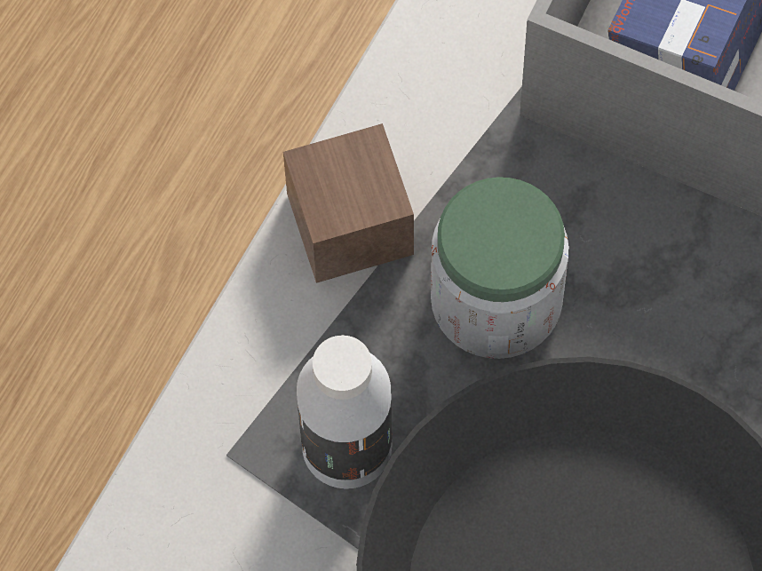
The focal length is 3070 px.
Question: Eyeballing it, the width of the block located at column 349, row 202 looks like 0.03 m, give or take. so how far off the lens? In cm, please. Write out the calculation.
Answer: True span ≈ 6.2 cm
Endpoints: (295, 218), (403, 187)
Apparent span = √((403 - 295)² + (218 - 187)²) = 112 px
Distance = focal length × true span / apparent span = 3070 × 6.2 / 112 = 169.9 cm
